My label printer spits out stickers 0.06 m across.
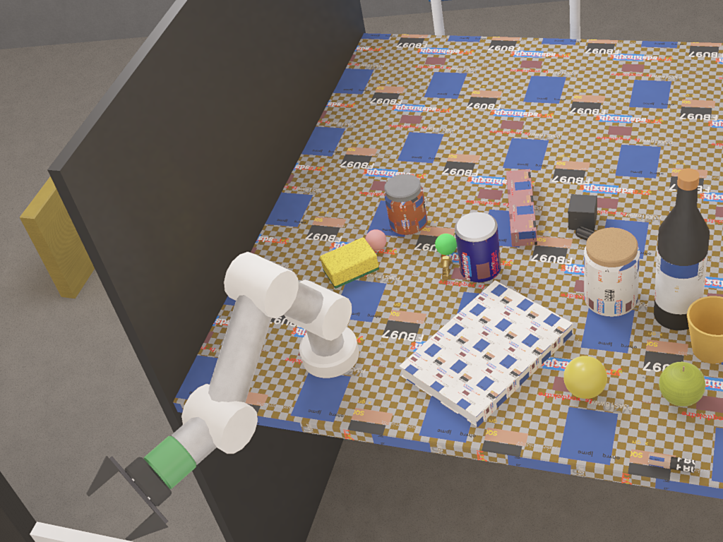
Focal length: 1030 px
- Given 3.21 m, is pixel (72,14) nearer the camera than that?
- no
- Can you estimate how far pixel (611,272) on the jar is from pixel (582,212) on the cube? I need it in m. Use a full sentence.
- As the crow flies, pixel (582,212) on the cube to pixel (611,272) on the jar is 0.23 m.
